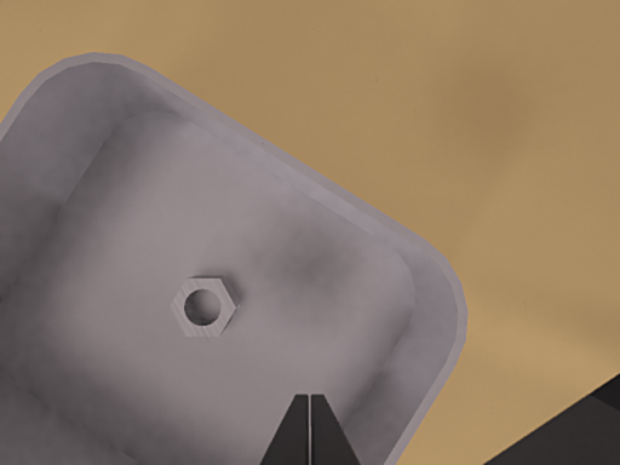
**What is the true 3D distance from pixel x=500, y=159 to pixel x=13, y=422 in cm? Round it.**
31 centimetres

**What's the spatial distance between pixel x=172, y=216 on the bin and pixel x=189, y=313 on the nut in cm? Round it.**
6 centimetres

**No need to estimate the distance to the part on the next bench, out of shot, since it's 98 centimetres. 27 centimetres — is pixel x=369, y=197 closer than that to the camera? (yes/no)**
yes

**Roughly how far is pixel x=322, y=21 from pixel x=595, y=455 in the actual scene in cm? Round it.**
138 centimetres

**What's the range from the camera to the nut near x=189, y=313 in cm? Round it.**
21 centimetres

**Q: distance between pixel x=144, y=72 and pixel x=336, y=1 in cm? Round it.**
13 centimetres

